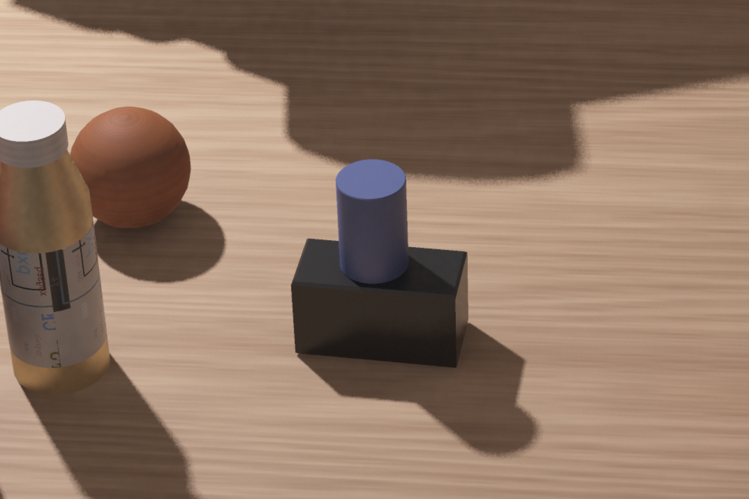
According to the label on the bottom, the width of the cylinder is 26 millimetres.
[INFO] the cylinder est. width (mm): 26
